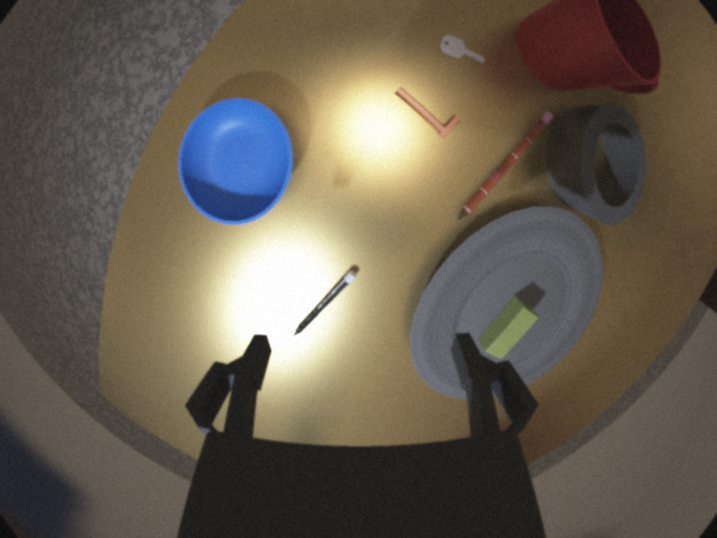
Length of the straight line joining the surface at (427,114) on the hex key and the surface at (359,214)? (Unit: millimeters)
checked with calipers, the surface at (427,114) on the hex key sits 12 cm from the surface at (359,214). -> 120mm.
